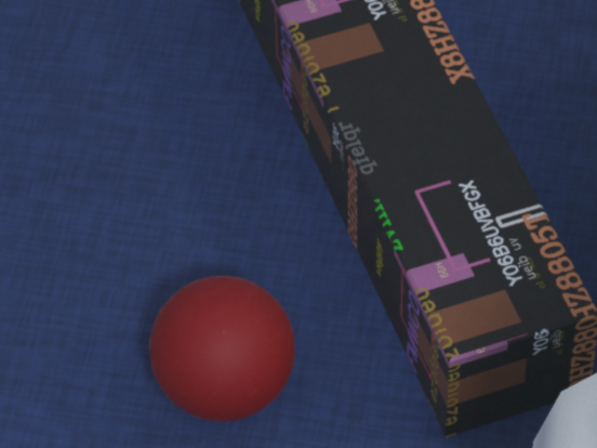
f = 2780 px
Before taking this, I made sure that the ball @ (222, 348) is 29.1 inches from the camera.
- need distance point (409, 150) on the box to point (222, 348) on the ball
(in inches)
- The direct distance between point (409, 150) on the box and point (222, 348) on the ball works out to 3.3 inches.
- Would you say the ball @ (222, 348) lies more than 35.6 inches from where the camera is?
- no
